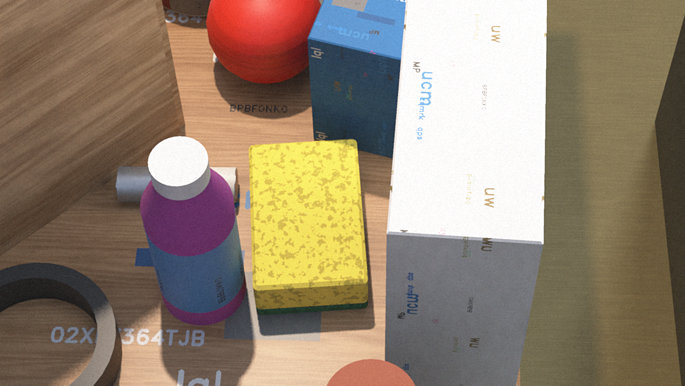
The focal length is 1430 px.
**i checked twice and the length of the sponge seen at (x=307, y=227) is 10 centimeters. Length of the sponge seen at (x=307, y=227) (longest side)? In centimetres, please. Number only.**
10

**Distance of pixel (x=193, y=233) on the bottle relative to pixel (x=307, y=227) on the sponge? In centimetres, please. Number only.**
9

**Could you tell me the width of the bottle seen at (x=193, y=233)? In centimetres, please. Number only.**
5

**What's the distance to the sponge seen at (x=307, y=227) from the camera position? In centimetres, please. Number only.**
80

